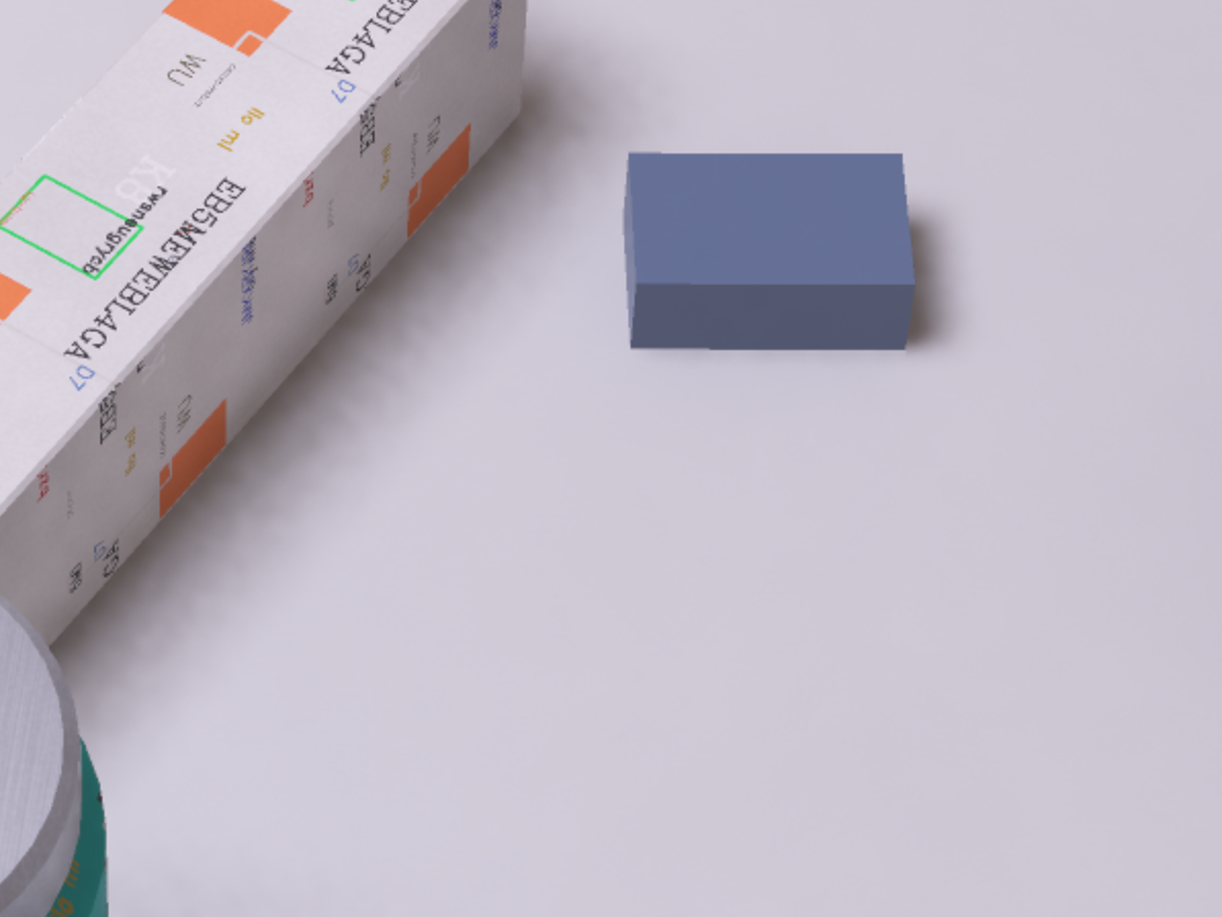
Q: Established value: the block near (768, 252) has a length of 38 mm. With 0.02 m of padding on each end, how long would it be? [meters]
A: 0.078 m
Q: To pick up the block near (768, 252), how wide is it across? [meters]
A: roughly 0.027 m
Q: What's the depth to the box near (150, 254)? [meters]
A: roughly 0.738 m
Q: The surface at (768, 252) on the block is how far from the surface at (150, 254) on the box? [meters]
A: roughly 0.089 m
